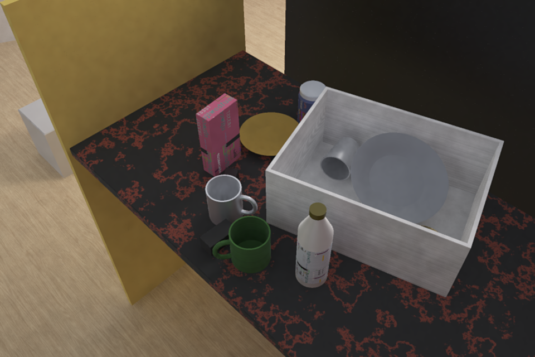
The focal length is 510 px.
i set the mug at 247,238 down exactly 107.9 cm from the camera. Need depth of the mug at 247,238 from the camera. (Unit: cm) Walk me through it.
Distance = 107.9 cm (given)
There's nothing to calculate: the depth is 107.9 cm.
